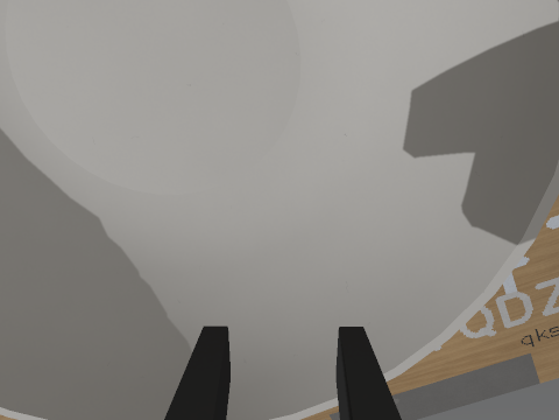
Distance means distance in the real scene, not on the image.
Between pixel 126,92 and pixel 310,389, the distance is 3.8 inches.
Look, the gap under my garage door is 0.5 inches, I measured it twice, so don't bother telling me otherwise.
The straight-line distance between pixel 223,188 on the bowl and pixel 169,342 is 2 inches.
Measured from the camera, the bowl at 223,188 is 6.7 inches away.
